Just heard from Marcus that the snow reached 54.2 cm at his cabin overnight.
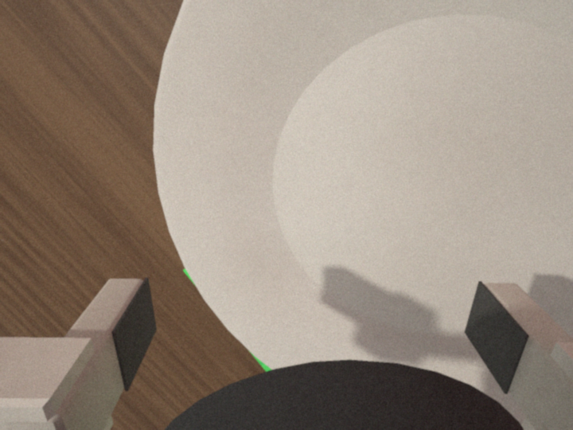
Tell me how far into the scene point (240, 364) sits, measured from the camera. 23 cm.
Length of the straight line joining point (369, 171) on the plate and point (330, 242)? 3.8 cm.
